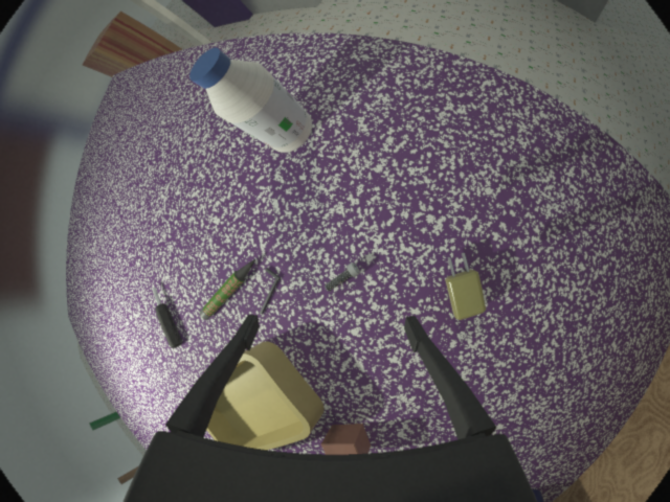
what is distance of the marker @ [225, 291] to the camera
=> About 10.2 inches
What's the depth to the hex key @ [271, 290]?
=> About 10 inches
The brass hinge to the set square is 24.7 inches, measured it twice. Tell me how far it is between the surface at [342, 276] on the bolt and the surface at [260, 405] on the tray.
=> About 8.2 inches
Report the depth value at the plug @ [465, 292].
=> About 7 inches
